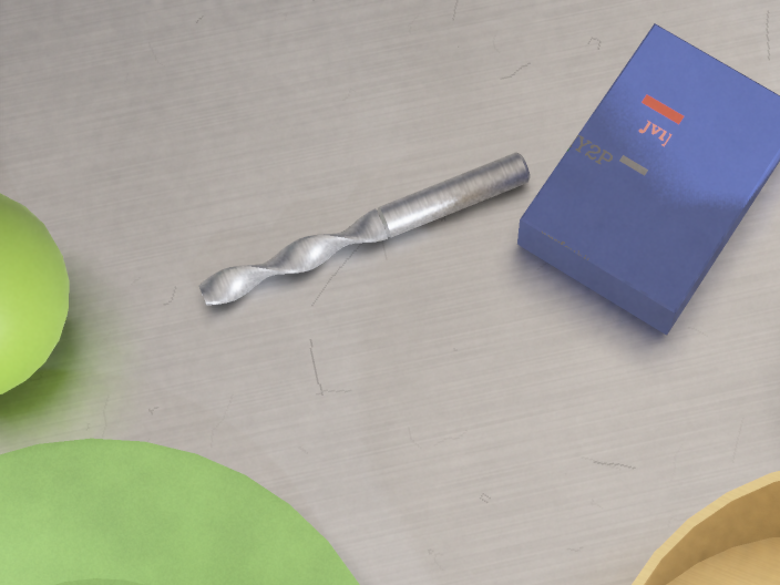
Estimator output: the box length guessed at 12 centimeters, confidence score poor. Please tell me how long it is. 9.7 centimeters
